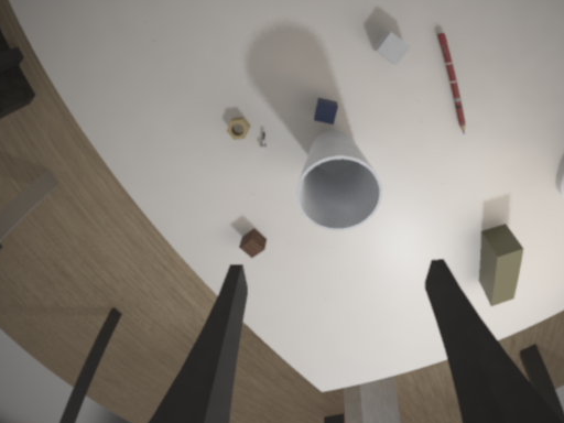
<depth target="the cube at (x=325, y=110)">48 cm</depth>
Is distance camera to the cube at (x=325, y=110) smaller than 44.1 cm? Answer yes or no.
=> No.
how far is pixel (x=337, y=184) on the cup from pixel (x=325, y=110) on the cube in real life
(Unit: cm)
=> 13.2 cm.
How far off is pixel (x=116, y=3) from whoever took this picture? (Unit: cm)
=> 42.2 cm.
